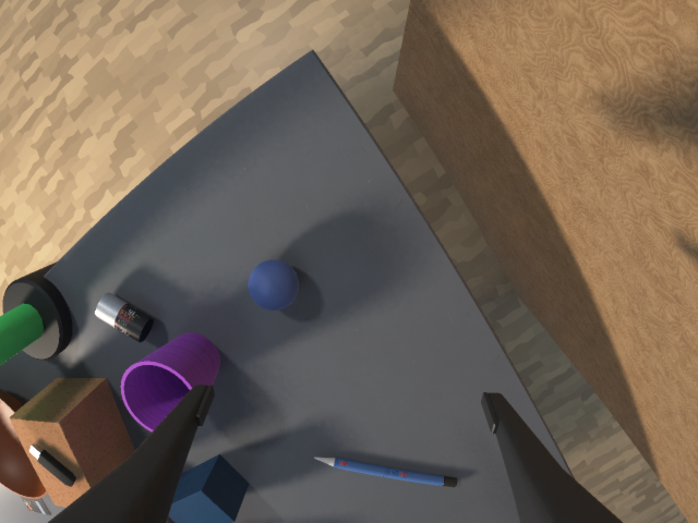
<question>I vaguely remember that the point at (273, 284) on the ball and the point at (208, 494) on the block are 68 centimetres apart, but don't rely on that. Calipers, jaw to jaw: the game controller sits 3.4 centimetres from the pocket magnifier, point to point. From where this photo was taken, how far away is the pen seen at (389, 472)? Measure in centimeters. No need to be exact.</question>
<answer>40</answer>
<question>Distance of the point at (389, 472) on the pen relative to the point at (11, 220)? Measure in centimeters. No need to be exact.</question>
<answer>150</answer>
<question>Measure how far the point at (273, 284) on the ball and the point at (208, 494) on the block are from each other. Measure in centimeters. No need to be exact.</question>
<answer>22</answer>
